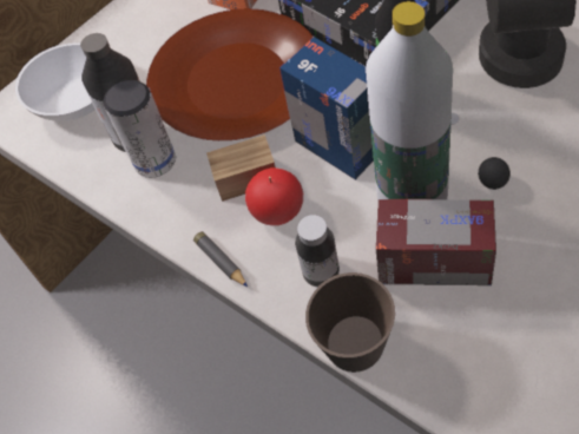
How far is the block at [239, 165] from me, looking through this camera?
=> 99 cm
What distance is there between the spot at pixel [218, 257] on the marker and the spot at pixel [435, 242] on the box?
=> 25.7 cm
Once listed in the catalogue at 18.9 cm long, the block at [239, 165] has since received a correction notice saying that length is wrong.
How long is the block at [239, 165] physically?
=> 7.3 cm
